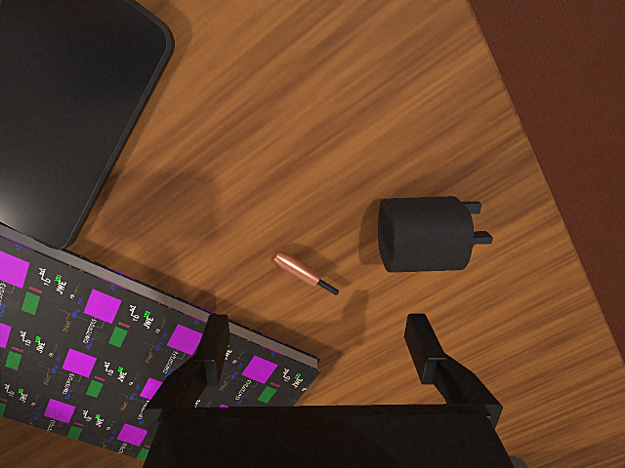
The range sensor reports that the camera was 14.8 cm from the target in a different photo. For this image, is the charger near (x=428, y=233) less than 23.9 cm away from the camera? yes
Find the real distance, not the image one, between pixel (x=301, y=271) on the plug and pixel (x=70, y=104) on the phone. 15.4 cm
